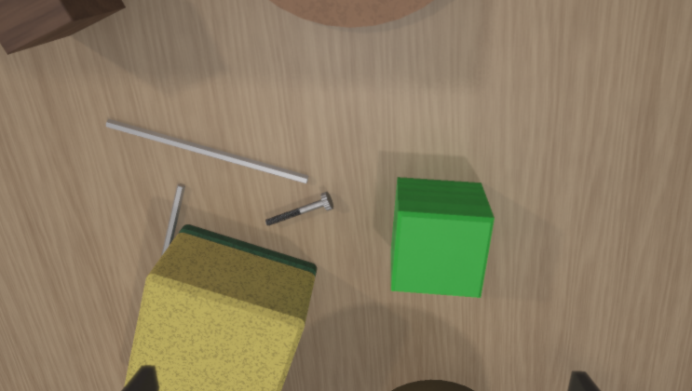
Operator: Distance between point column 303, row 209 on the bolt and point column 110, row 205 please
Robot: About 79 millimeters.
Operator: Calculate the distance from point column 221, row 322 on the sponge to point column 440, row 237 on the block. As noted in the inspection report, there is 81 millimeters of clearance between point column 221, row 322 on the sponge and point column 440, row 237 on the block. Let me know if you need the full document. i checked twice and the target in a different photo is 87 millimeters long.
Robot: 81 millimeters.
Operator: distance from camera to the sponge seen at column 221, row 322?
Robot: About 195 millimeters.
